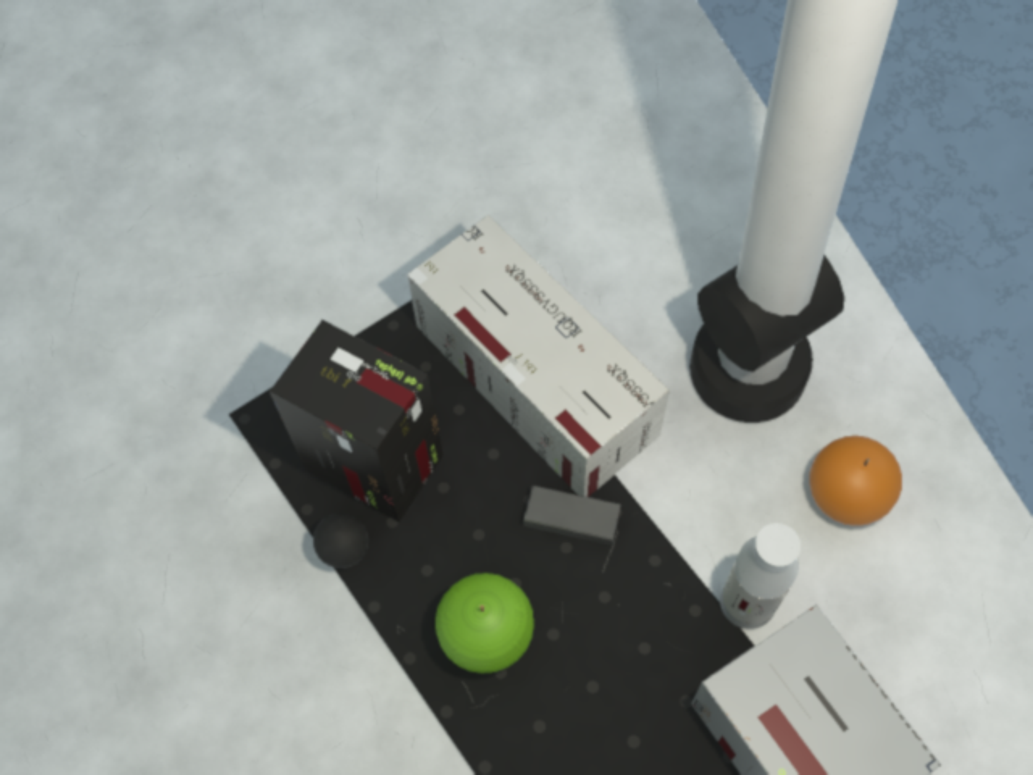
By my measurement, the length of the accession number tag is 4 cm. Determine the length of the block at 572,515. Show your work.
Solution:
Distance ≈ 98.3 cm
Edge pixels: (528, 505), (615, 524)
Span in the image = √((615 − 528)² + (524 − 505)²) = 89 px
Focal length ≈ 1250 px
True span = distance × span in the image ÷ focal length = 98.3 × 89 ÷ 1250 = 7.0 cm
